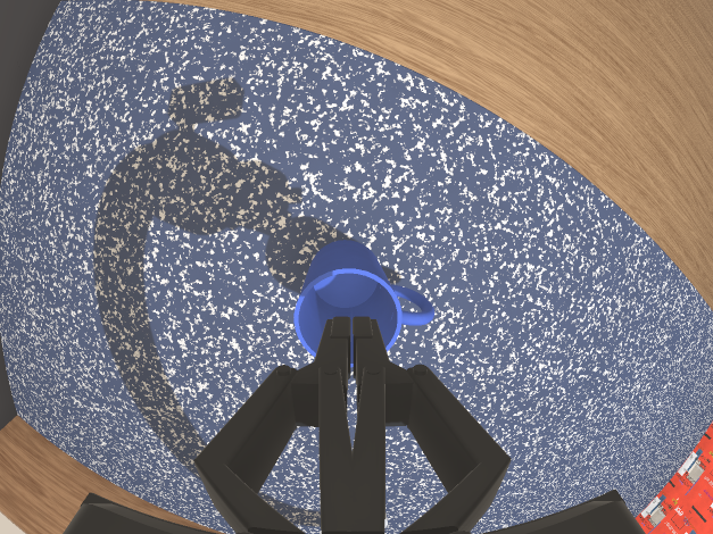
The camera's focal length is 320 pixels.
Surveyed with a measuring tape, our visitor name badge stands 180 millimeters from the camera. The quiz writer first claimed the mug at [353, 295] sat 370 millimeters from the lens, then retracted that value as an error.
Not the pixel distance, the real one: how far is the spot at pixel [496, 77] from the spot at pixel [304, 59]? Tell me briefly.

About 1184 millimeters apart.

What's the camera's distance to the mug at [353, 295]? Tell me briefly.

315 millimeters, roughly.

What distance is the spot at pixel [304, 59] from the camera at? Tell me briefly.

260 millimeters.

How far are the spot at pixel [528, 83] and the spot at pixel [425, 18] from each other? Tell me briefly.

approx 511 millimeters

